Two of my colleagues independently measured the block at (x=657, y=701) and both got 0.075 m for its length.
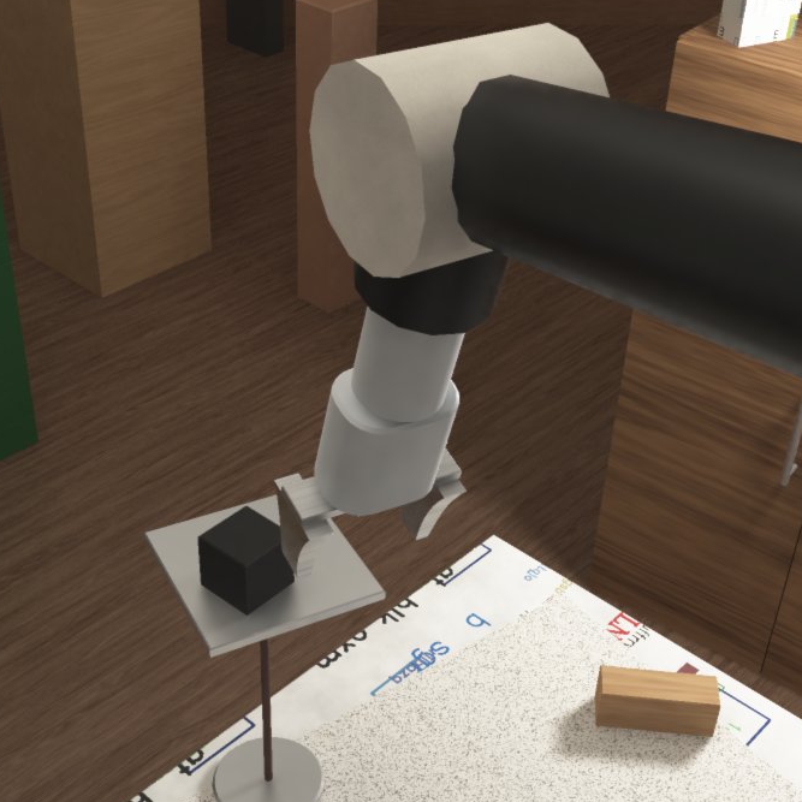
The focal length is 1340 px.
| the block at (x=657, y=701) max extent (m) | 0.075 |
